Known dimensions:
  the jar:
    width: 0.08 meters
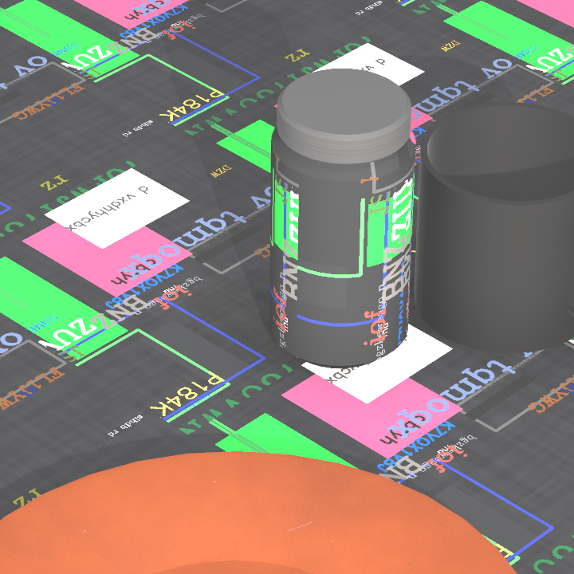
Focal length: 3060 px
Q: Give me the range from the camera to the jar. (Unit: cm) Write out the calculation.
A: Actual size: about 8.0 cm (given)
Endpoints: (270, 217), (412, 219)
Size in the image = sqrt((412 - 270)^2 + (219 - 217)^2) = 142 px
Depth = focal length * actual size / size in the image = 3060 * 8.0 / 142 = 172.4 cm
